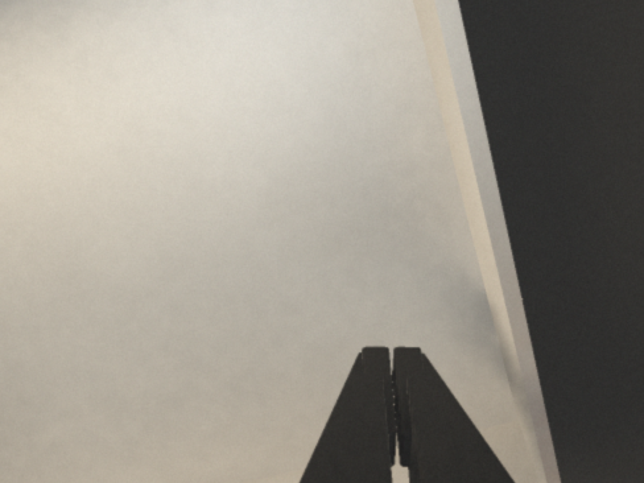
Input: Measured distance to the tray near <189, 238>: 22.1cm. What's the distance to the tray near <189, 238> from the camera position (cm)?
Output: 22.1 cm
